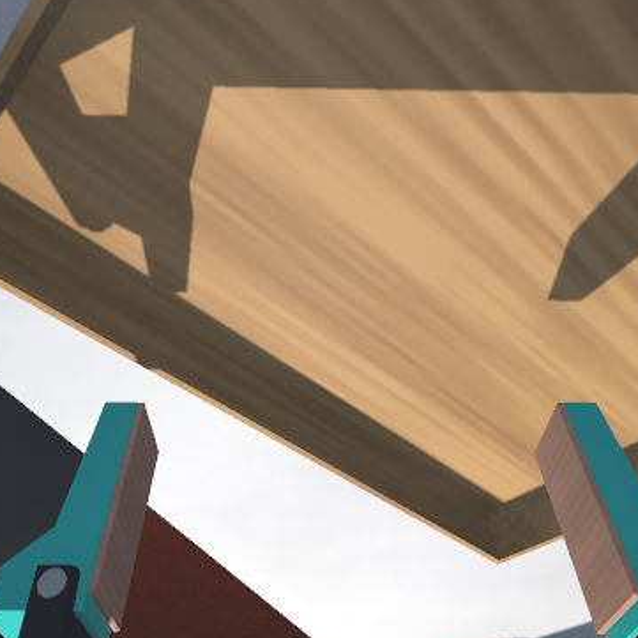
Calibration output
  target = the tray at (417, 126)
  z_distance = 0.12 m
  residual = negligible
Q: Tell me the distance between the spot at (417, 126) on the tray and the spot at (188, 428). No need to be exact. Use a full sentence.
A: Between the spot at (417, 126) on the tray and the spot at (188, 428), the distance is 0.13 m.
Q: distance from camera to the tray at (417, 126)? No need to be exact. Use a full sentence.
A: The tray at (417, 126) sits 0.12 m from the camera.
